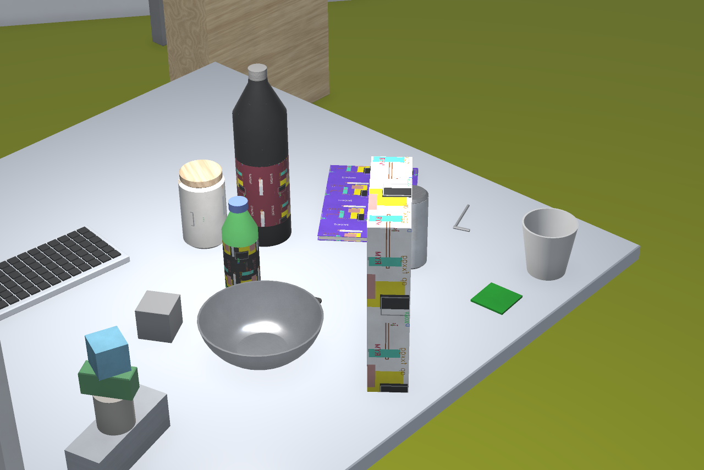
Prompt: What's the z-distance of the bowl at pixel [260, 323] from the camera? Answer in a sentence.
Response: Along the camera's viewing axis, the bowl at pixel [260, 323] is 2.08 m out.

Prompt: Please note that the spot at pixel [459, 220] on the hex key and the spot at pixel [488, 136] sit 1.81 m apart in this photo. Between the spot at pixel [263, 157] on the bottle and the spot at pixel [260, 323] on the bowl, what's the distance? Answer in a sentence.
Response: In the real scene, the spot at pixel [263, 157] on the bottle and the spot at pixel [260, 323] on the bowl are separated by 0.29 m, point to point.

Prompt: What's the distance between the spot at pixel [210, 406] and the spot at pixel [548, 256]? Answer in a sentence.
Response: In the real scene, the spot at pixel [210, 406] and the spot at pixel [548, 256] are separated by 0.62 m, point to point.

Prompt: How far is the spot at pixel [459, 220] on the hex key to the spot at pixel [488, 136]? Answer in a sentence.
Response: Going straight from the spot at pixel [459, 220] on the hex key to the spot at pixel [488, 136] covers 1.81 m.

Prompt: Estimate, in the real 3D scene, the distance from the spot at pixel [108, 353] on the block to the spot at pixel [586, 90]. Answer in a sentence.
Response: The vector from the spot at pixel [108, 353] on the block to the spot at pixel [586, 90] has a length of 2.93 m.

